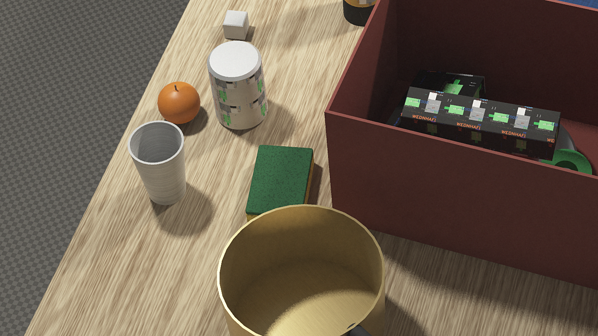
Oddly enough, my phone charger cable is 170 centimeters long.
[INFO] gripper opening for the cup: 7 centimeters
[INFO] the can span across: 7 centimeters
